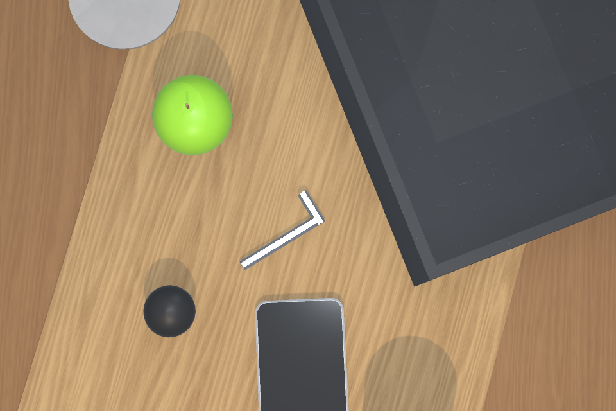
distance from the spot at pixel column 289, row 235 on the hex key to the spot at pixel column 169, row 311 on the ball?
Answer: around 120 millimetres
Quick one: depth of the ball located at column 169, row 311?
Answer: around 841 millimetres
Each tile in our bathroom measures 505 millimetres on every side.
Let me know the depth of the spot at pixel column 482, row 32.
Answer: around 907 millimetres
